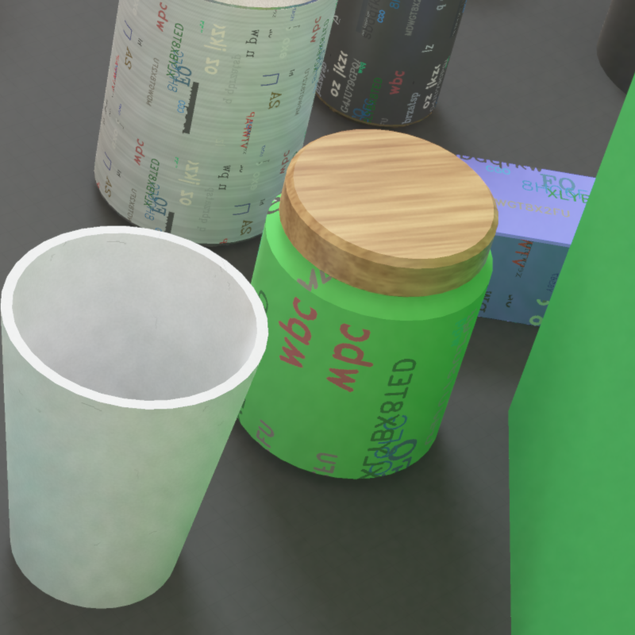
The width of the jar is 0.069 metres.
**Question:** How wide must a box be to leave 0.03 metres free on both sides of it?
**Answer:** 0.129 metres

